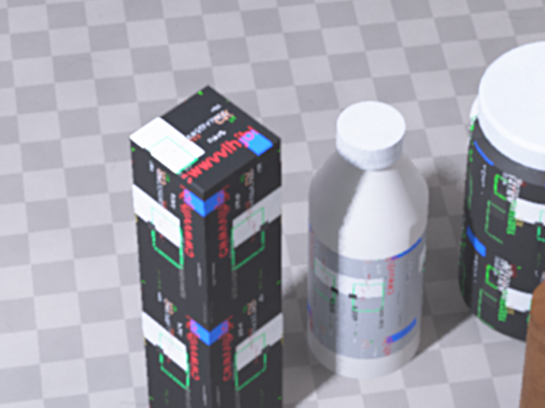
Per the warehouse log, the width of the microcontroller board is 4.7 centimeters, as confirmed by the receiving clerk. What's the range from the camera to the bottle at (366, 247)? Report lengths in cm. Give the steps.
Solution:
Real span ≈ 5.4 cm
Edge pixels: (308, 237), (425, 243)
Span in the image = √((425 - 308)² + (243 - 237)²) = 117 px
Focal length ≈ 2250 px
Depth = focal length × real span / span in the image = 2250 × 5.4 / 117 = 103.8 cm
